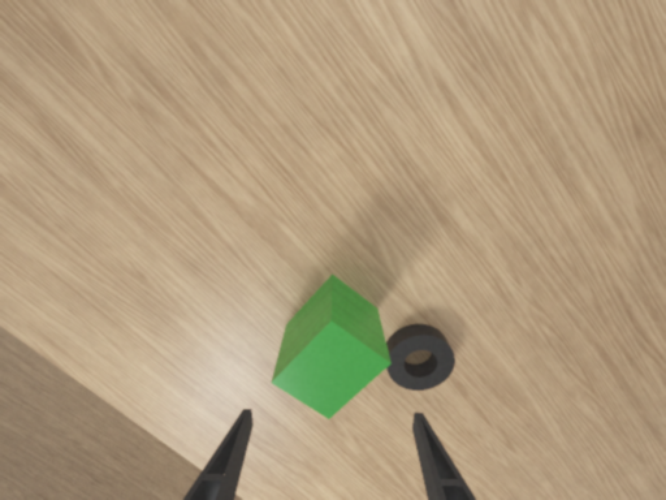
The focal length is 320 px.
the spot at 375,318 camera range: 0.28 meters
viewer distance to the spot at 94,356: 0.33 meters
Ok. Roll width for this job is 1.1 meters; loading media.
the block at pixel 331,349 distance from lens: 0.23 meters
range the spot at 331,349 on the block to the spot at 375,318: 0.07 meters
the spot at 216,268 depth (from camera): 0.29 meters
